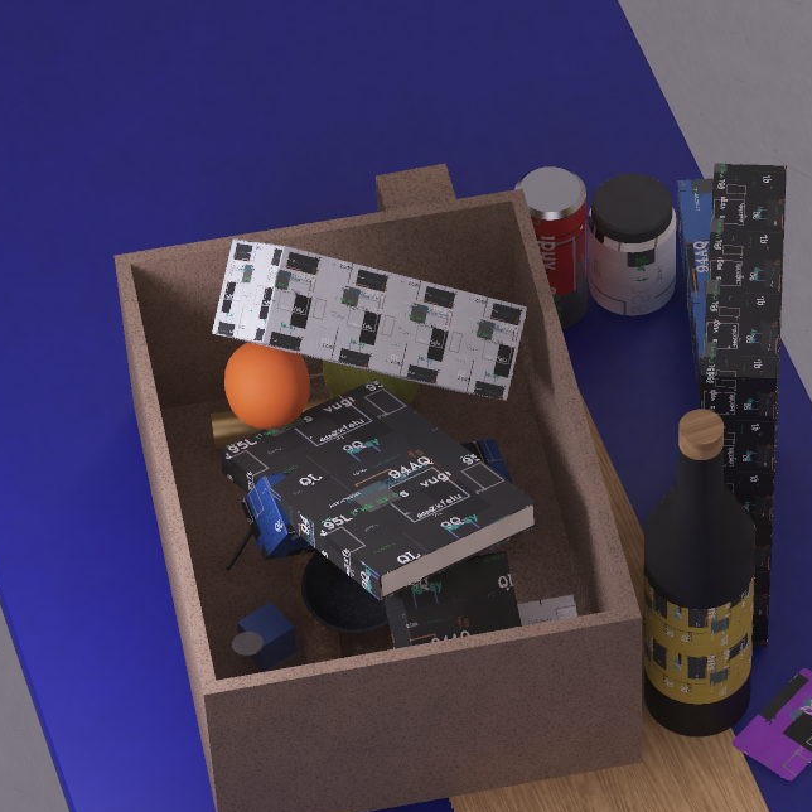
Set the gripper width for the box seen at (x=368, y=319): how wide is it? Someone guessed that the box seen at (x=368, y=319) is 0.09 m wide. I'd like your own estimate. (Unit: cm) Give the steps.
Depth ≈ 330.9 cm
Edge pixels: (358, 367), (381, 270)
Apparent size = sqrt((381 - 358)^2 + (367 - 270)^2) = 100 px
Focal length ≈ 4760 px
True size = depth * apparent size / focal length = 330.9 * 100 / 4760 = 7.0 cm
